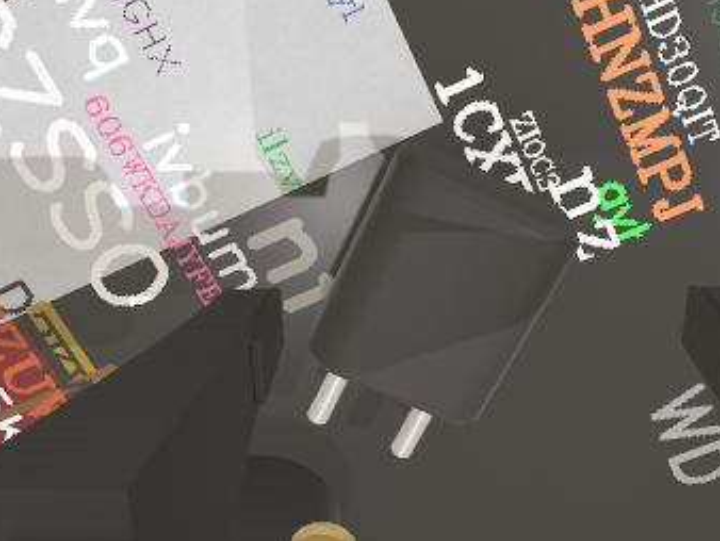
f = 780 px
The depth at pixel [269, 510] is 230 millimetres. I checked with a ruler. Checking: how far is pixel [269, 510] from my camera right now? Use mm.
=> 230 millimetres
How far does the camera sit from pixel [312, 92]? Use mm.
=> approximately 205 millimetres
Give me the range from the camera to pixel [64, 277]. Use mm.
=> approximately 231 millimetres
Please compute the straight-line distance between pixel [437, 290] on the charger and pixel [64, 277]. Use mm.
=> approximately 111 millimetres
